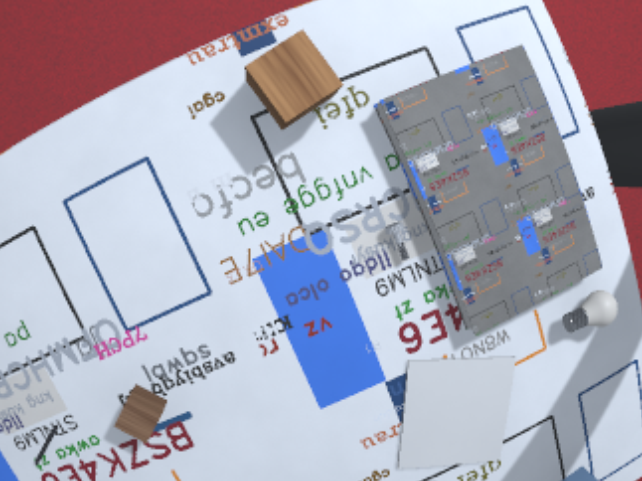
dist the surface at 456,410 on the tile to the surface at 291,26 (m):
0.33
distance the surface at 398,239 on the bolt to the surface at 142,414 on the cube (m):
0.23
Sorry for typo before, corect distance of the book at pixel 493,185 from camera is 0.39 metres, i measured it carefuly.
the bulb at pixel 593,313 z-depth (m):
0.407
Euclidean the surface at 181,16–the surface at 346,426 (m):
0.864
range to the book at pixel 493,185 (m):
0.39
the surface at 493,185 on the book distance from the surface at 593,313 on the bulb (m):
0.14
